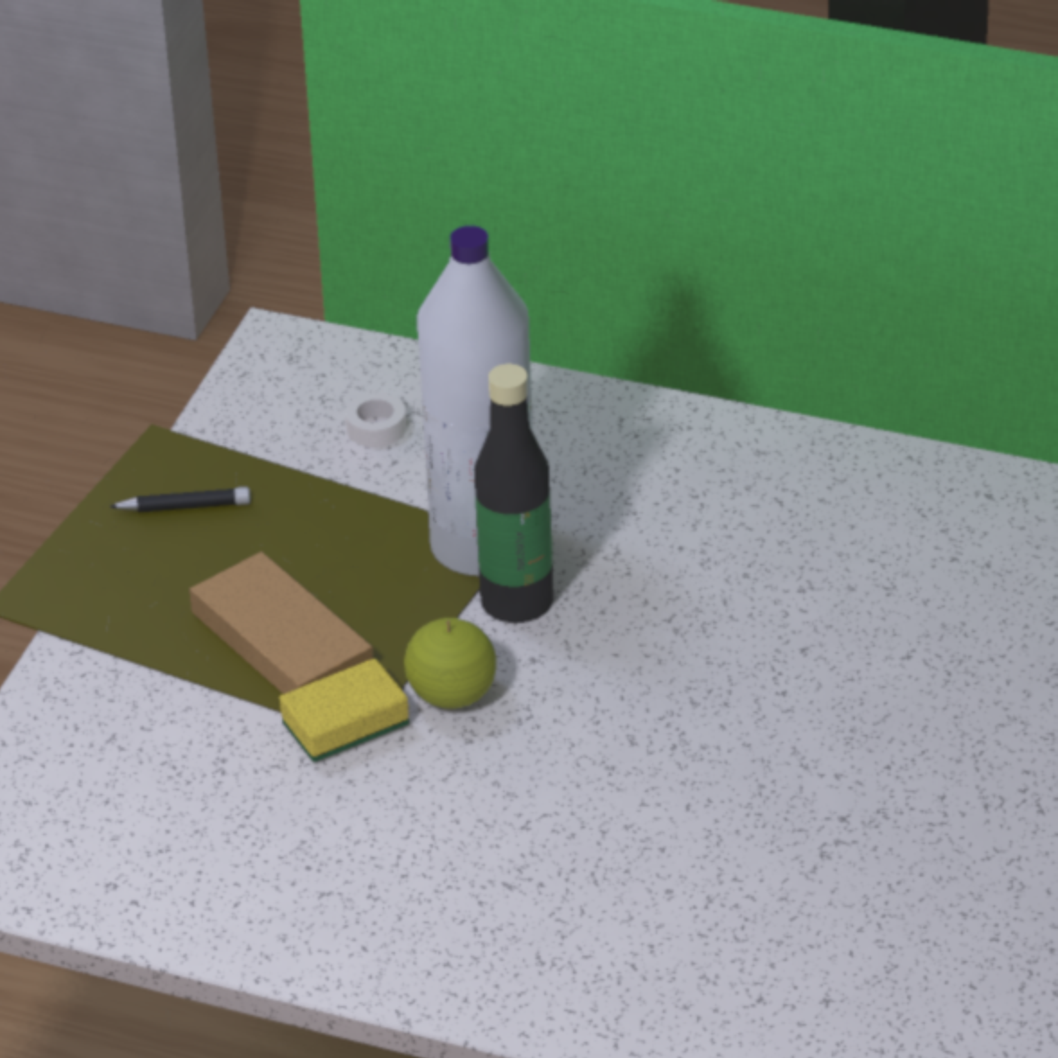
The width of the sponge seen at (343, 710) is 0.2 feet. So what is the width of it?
0.2 feet.

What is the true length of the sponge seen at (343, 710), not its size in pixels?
0.3 feet.

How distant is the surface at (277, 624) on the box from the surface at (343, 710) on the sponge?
0.4 feet.

